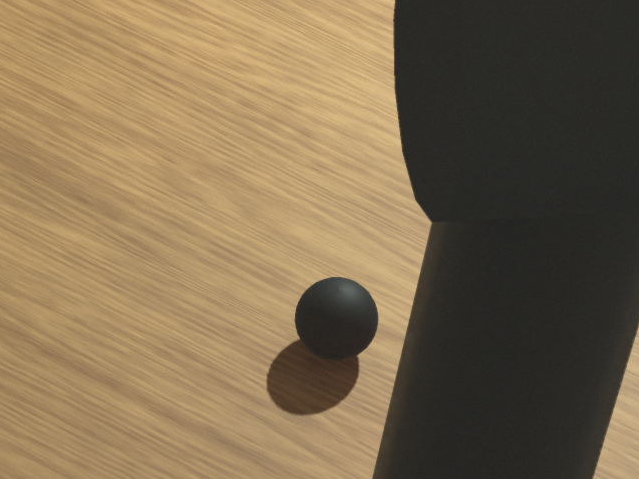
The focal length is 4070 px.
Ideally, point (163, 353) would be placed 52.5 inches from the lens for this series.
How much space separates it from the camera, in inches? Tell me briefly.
Looks like 76.2 inches.

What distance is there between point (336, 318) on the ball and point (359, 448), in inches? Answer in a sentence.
It comes to 2.5 inches.

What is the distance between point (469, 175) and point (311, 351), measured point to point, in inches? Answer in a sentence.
They're about 35.7 inches apart.

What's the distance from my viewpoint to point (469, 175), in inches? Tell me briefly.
40.5 inches, roughly.

